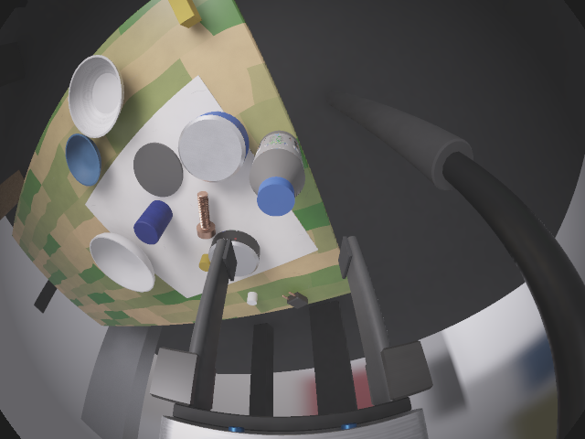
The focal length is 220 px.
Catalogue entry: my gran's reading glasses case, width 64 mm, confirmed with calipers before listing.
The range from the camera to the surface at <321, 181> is 1293 mm.
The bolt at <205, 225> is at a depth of 308 mm.
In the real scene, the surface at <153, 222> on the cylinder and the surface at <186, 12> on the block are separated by 274 mm, point to point.
